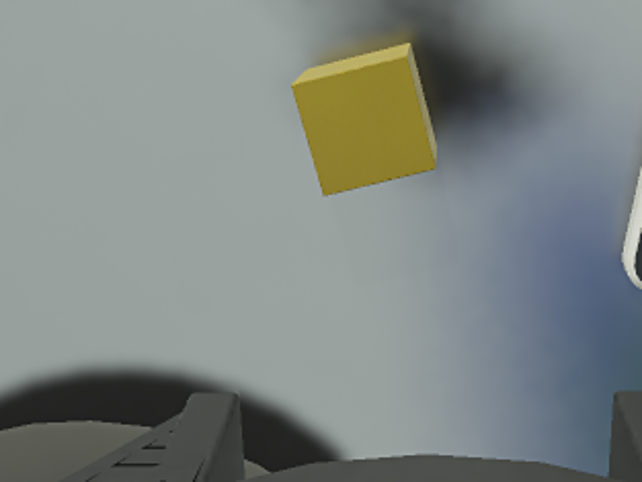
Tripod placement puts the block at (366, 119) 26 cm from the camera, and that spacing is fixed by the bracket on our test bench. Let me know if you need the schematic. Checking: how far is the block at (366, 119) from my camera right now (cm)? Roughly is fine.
Depth: 26 cm.
